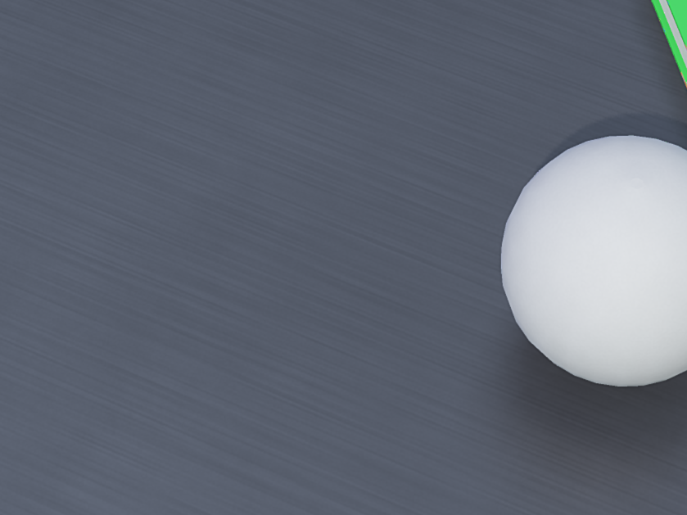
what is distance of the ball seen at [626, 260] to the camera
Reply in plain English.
I'd estimate 58.6 centimeters.
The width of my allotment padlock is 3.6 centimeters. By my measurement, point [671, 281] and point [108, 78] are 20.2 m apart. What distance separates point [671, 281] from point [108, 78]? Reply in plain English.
20.2 m can't be right. It looks like about 20.2 centimeters.
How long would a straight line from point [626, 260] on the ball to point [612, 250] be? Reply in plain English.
I'd say 0.4 centimeters.
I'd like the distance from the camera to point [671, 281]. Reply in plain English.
It's roughly 58.7 centimeters from the lens.
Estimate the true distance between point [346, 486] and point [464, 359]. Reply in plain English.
About 5.2 centimeters, straight-line.
